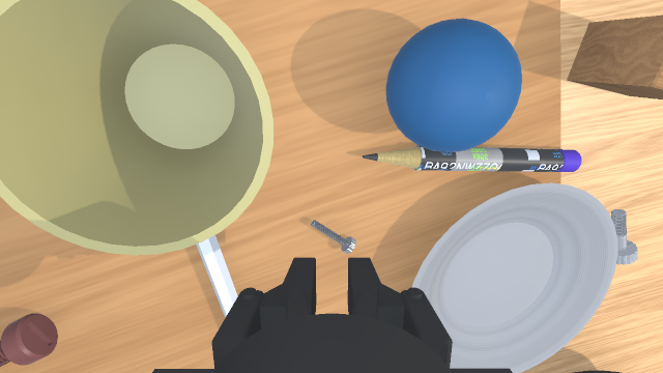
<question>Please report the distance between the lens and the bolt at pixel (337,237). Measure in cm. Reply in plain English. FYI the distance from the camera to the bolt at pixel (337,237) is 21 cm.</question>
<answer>From what you told me, 21 cm.</answer>
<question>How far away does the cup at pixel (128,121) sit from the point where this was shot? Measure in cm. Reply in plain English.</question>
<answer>16.3 cm.</answer>
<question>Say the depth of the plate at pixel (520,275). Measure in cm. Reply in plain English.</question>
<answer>25.6 cm from the camera.</answer>
